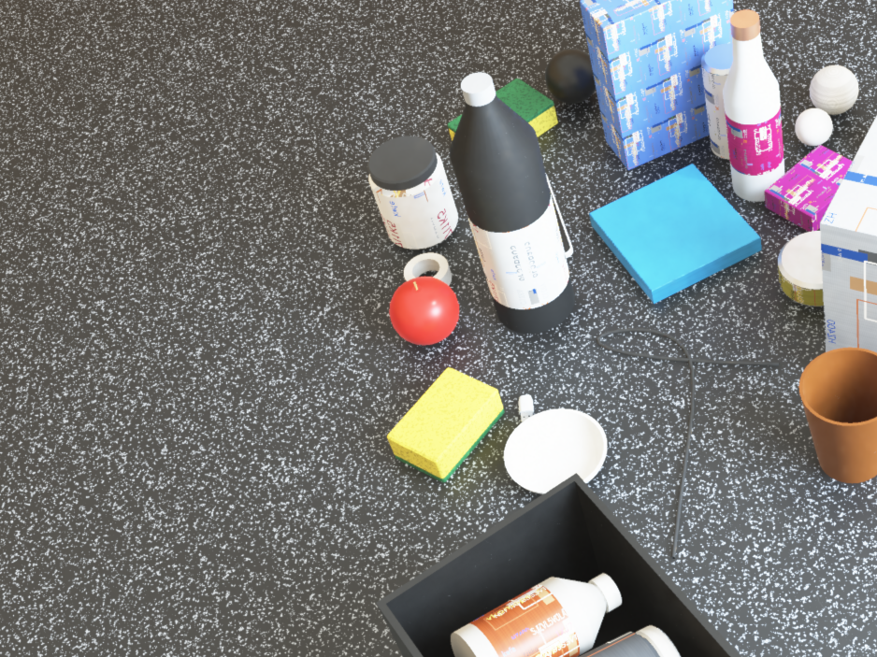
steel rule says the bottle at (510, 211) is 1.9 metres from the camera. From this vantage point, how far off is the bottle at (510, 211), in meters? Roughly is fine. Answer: 1.9 metres.
